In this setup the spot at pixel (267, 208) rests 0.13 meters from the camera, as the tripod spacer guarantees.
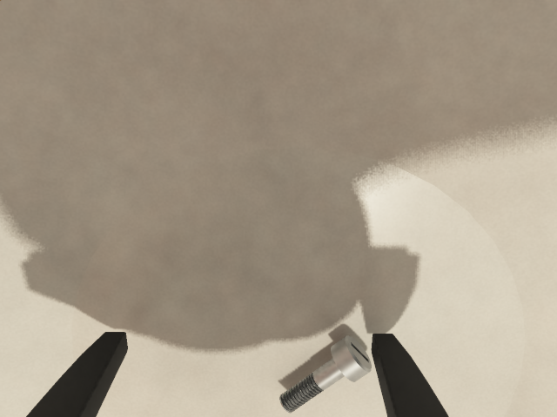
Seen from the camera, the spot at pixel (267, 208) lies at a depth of 0.13 meters.
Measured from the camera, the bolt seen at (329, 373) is 0.138 meters away.
